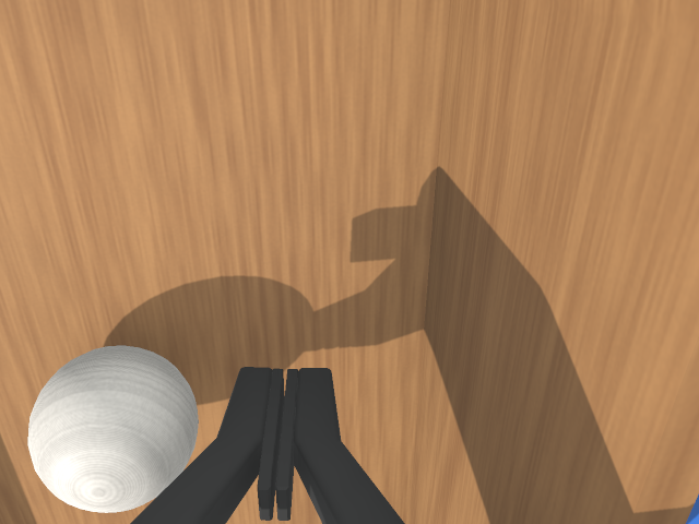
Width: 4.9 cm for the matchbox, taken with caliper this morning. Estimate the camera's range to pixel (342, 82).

I'd say 11.5 cm.

